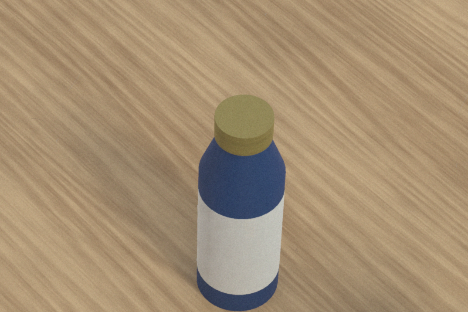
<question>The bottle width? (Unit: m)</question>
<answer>about 0.044 m</answer>
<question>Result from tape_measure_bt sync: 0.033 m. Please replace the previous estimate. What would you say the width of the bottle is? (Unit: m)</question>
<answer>0.033 m</answer>
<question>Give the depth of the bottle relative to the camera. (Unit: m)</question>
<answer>about 0.682 m</answer>
